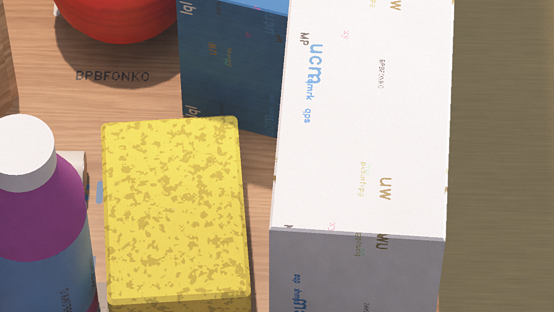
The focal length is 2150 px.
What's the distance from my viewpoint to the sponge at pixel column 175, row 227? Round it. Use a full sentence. The range from the camera to the sponge at pixel column 175, row 227 is 97cm.
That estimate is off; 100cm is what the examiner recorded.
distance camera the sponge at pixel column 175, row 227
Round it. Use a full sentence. Along the camera's viewing axis, the sponge at pixel column 175, row 227 is 100cm out.
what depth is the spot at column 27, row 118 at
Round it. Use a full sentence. Seen from the camera, the spot at column 27, row 118 lies at a depth of 91cm.
